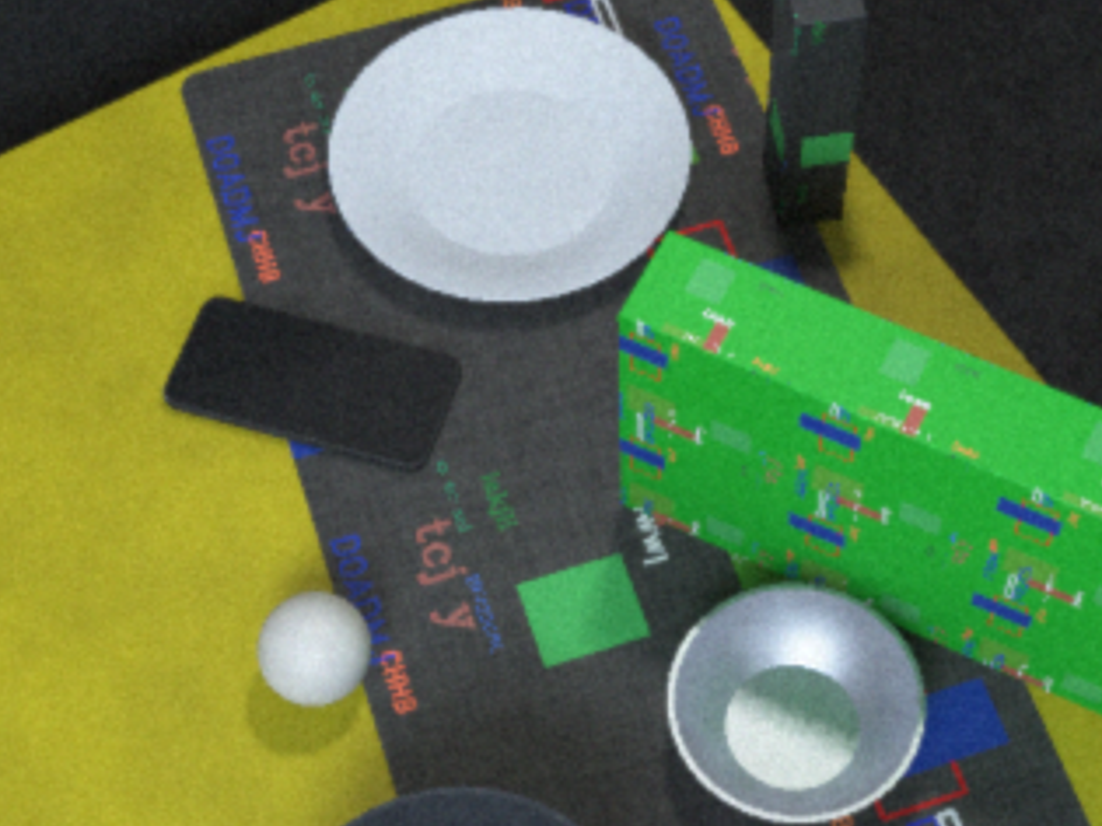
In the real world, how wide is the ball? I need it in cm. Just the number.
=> 5.4
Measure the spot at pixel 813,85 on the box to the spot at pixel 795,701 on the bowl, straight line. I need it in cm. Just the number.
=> 32.1
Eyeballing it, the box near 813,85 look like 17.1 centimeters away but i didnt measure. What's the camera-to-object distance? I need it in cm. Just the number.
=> 128
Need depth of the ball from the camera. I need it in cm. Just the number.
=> 119.4
